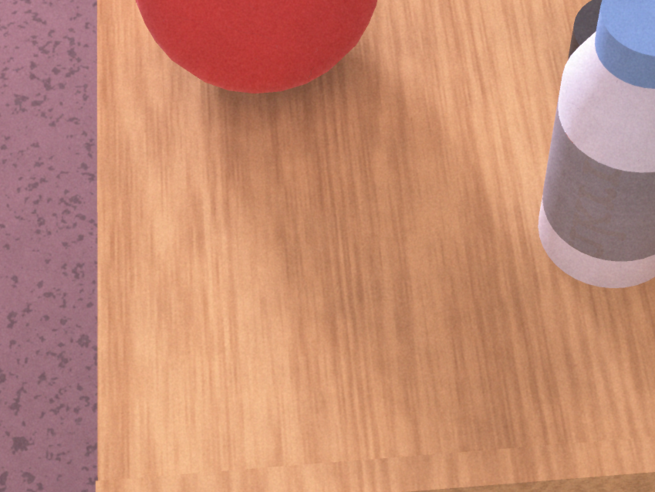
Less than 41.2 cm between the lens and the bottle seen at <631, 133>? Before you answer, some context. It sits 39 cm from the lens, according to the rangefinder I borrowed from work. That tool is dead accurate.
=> Yes
